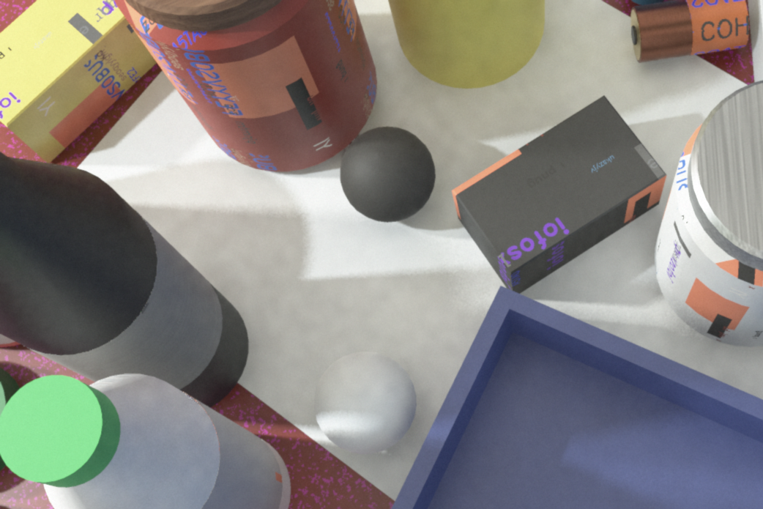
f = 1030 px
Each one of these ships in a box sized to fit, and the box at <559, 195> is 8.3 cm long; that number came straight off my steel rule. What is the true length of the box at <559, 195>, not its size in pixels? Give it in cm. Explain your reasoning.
Physical size = 8.3 cm (as stated)
Answer: 8.3 cm
